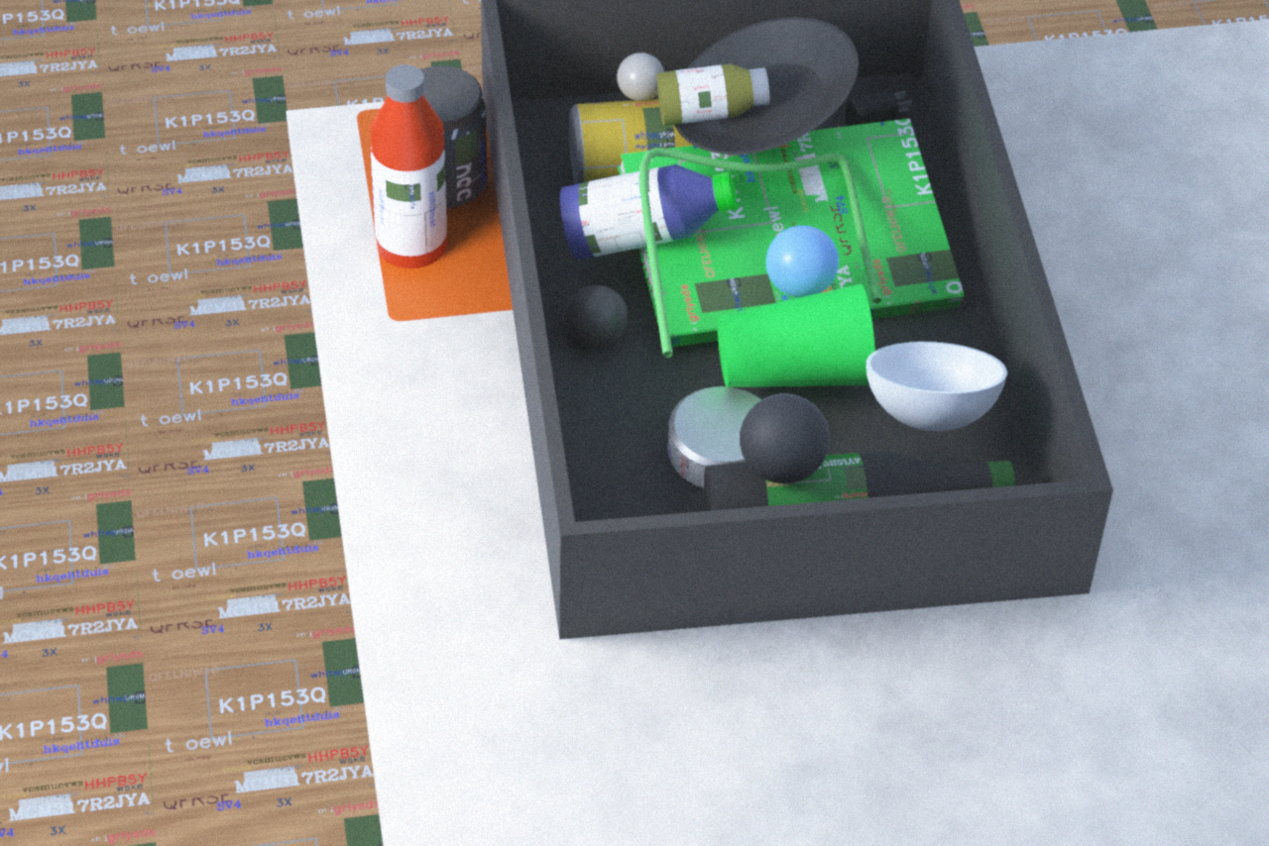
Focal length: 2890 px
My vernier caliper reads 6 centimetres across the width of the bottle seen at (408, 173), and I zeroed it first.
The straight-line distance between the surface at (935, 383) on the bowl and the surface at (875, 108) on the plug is 35 centimetres.
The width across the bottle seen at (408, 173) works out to 6 centimetres.
